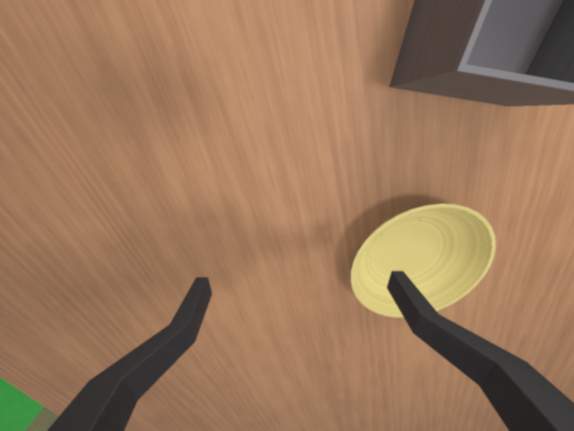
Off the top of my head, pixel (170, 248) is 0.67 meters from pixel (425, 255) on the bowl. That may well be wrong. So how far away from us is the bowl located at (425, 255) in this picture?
I'd say 0.23 meters.

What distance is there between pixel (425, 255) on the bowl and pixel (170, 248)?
It's about 0.27 meters.

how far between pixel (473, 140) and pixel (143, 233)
Looks like 0.32 meters.

